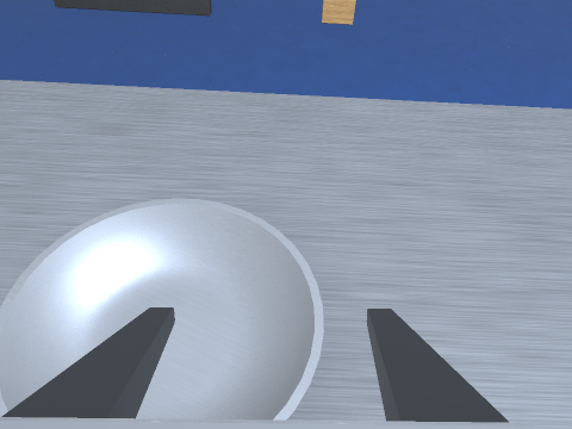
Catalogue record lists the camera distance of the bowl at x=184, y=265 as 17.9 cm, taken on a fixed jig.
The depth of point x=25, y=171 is 21.6 cm.
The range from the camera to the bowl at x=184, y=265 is 17.9 cm.
